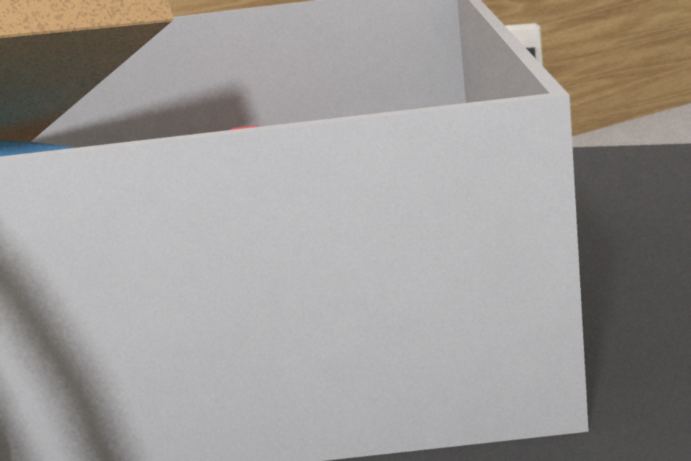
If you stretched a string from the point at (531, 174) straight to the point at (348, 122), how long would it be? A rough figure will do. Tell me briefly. About 6 centimeters.
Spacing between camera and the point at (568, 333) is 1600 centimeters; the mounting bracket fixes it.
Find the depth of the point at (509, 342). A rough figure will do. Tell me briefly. Estimated at 42 centimeters.
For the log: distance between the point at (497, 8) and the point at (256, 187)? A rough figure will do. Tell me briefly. Somewhere around 381 centimeters.
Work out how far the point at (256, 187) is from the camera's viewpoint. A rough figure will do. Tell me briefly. Depth: 40 centimeters.
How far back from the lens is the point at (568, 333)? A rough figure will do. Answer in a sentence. 1600 centimeters can't be right. It looks like about 42 centimeters.
